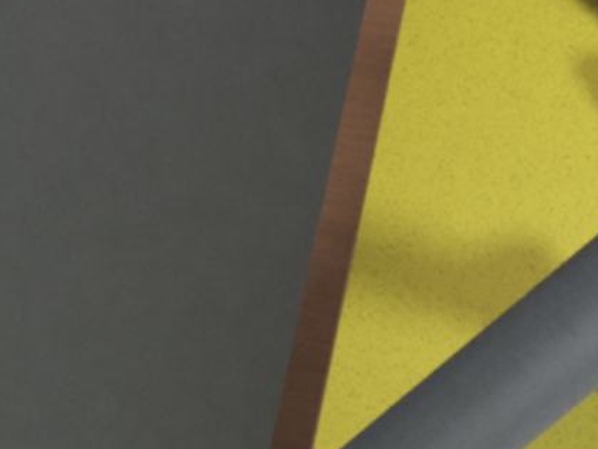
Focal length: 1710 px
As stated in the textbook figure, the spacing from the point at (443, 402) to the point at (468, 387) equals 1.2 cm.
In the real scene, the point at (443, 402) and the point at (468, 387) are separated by 1.2 cm, point to point.
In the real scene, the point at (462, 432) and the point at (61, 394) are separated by 110.2 cm, point to point.
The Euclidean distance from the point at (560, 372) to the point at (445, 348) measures 48.4 cm.
